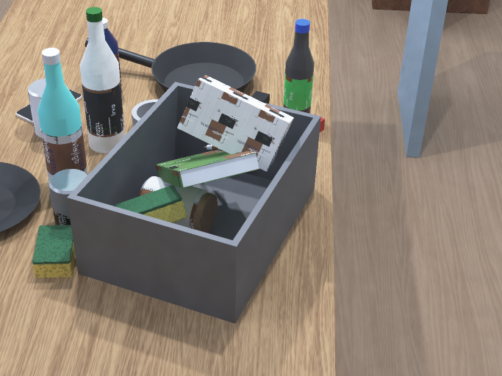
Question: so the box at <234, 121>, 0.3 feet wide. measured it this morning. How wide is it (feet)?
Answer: 0.3 feet

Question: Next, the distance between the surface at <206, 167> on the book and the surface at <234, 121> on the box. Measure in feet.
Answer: 0.3 feet

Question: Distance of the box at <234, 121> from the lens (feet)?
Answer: 4.3 feet

